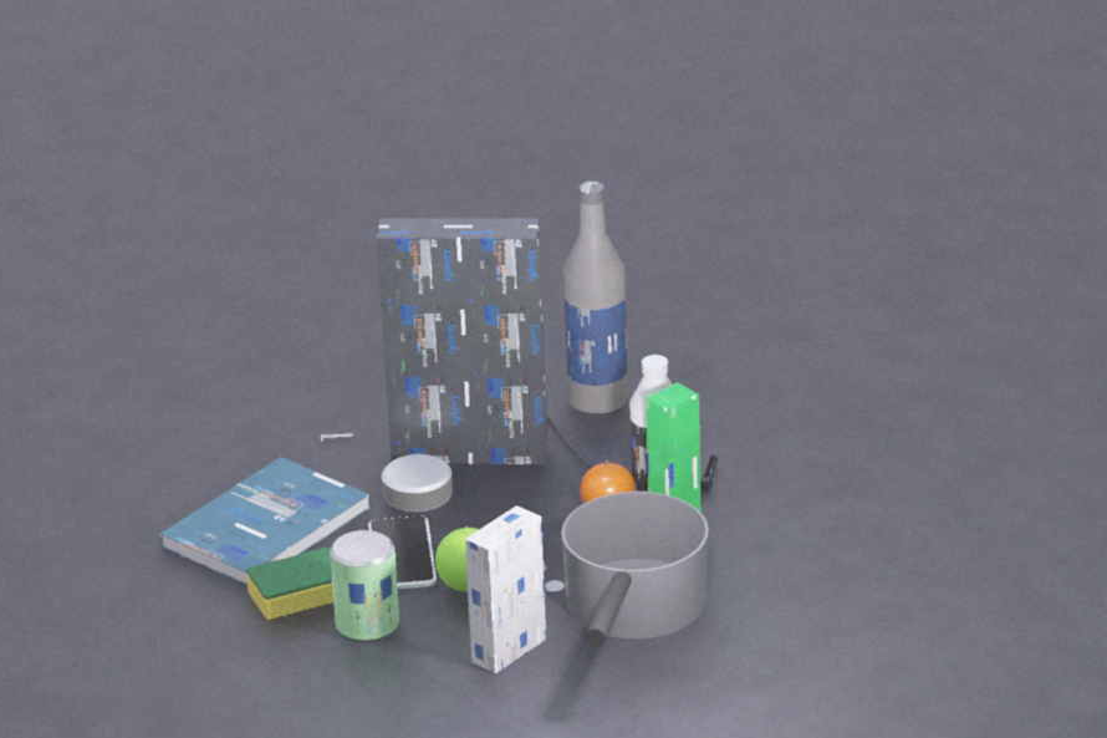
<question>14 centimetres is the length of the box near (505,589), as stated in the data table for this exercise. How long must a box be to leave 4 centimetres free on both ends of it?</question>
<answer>22 centimetres.</answer>
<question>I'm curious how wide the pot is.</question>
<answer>13 centimetres.</answer>
